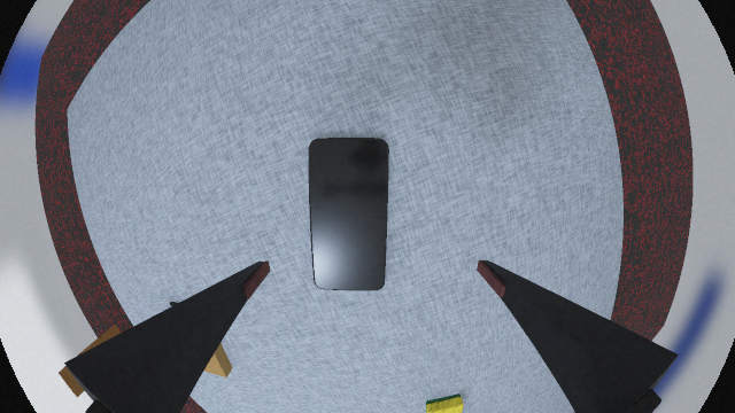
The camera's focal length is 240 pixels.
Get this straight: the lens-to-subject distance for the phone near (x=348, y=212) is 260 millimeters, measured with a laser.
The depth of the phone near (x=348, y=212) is 260 millimeters.
